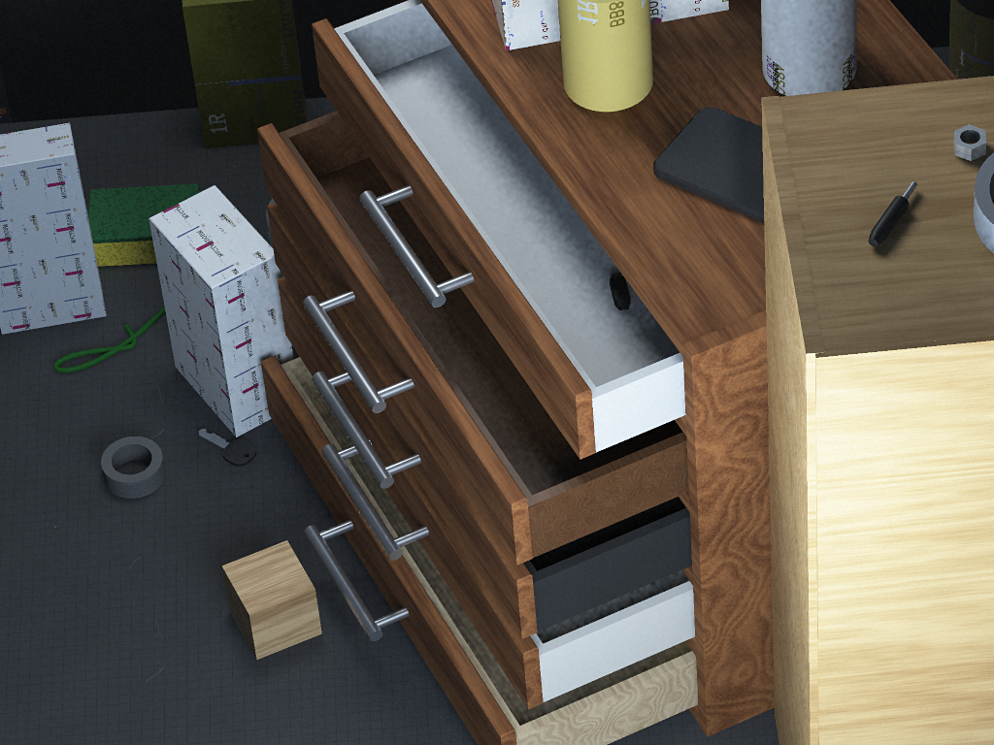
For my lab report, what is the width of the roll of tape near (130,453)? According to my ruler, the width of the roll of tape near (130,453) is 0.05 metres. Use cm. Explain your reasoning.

Actual span = 5.0 cm (as stated)
There's nothing to calculate: the width is 5.0 cm.
